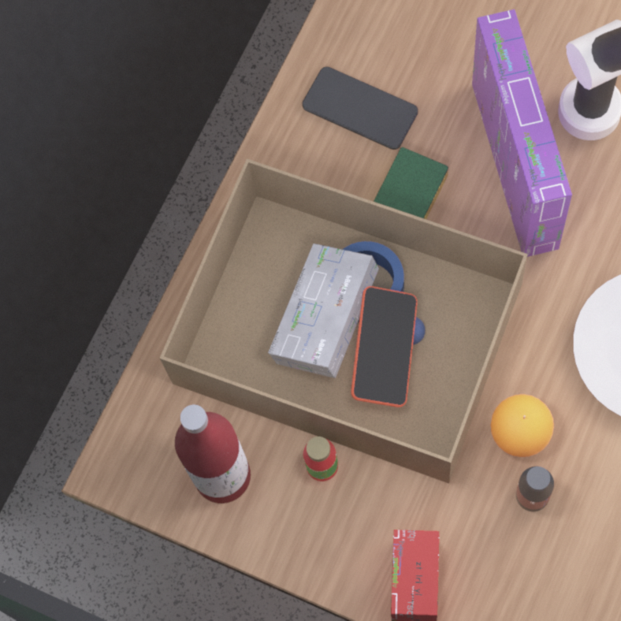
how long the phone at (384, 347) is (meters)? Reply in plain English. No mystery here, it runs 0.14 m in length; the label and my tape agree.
It's 0.14 m long.
